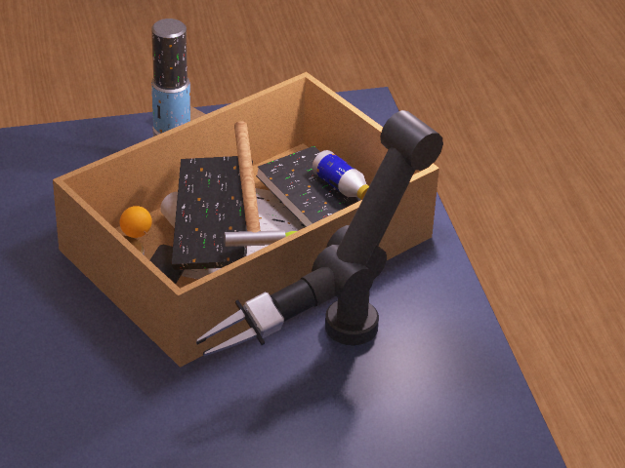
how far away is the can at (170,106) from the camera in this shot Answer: 3.11 m
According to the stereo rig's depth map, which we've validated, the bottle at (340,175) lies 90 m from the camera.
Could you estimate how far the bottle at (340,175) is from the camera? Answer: 90 m can't be right. It looks like about 3.08 m.
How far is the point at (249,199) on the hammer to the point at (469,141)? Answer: 1.63 m
